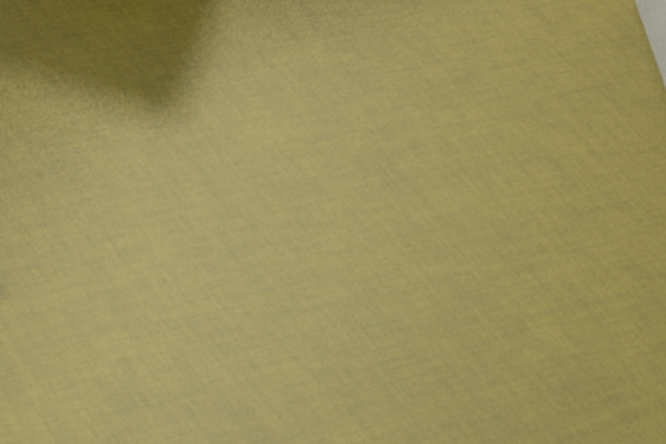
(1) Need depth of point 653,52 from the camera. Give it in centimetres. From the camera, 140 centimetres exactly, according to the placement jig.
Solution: 140
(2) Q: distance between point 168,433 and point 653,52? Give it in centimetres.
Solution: 46
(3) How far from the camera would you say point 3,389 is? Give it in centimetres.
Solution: 107
